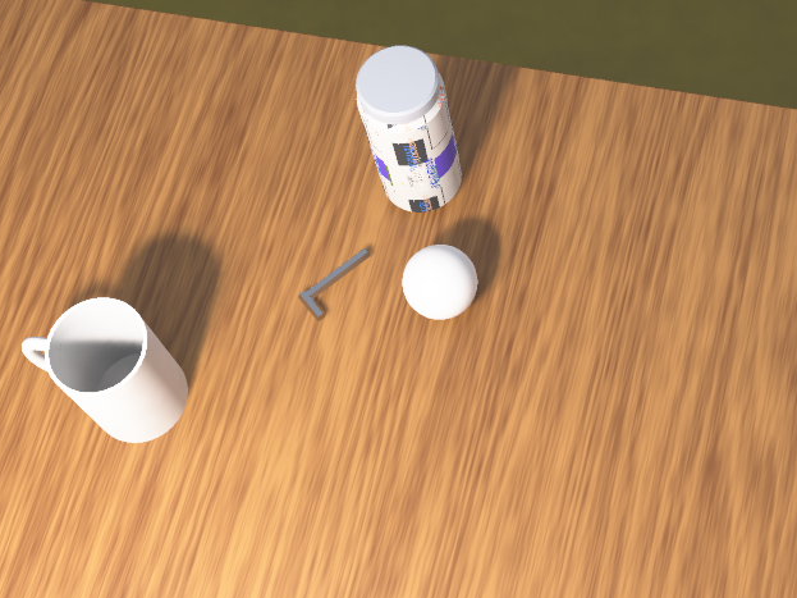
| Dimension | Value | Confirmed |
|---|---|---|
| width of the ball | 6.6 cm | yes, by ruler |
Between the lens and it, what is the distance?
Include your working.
Physical span = 6.6 cm, as given
Endpoints: (413, 307), (466, 255)
Apparent span = √((466 - 413)² + (307 - 255)²) = 74 px
Focal length ≈ 1400 px
Depth = focal length × physical span / apparent span = 1400 × 6.6 / 74 = 124.9 cm
